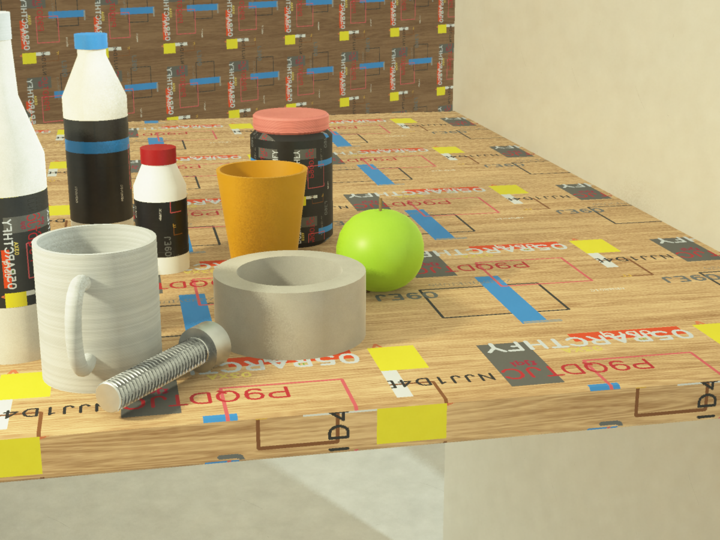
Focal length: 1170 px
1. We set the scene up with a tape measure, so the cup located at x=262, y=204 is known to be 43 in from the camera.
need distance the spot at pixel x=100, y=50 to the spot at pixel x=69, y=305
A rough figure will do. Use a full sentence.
The direct distance between the spot at pixel x=100, y=50 and the spot at pixel x=69, y=305 works out to 20 in.
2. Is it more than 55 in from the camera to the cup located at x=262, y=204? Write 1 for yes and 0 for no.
0
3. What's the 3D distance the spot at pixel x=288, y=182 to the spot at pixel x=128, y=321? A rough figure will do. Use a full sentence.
The Euclidean distance from the spot at pixel x=288, y=182 to the spot at pixel x=128, y=321 measures 12 in.
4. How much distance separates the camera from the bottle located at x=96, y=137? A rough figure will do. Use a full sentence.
In camera coordinates, the bottle located at x=96, y=137 has a depth of 48 in.
